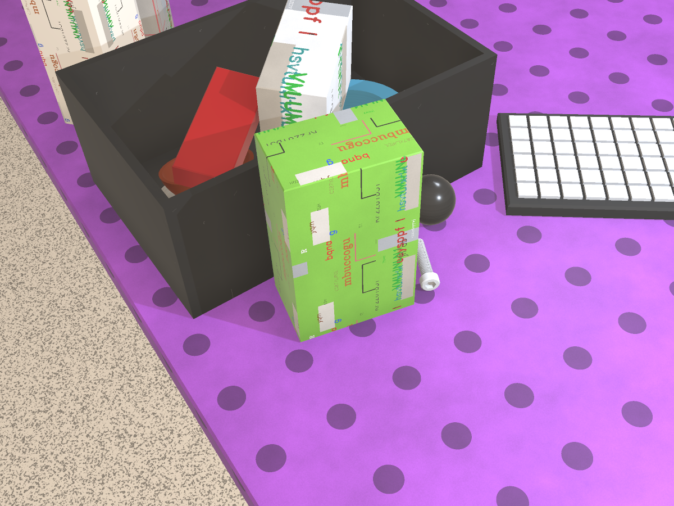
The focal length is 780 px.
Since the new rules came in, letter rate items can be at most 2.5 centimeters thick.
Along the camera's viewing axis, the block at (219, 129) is 60.8 centimeters out.
